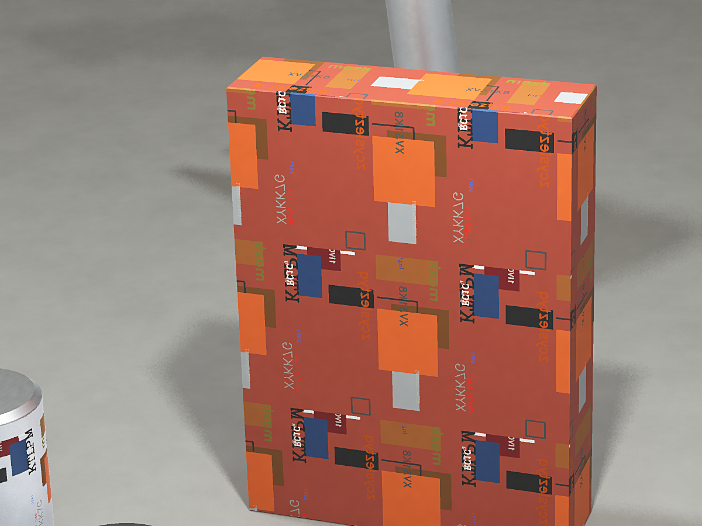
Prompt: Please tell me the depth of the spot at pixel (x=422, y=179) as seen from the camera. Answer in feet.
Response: 4.3 feet.

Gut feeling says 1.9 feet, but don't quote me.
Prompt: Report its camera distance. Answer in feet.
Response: 4.3 feet.

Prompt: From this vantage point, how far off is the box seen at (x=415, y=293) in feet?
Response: 4.4 feet.

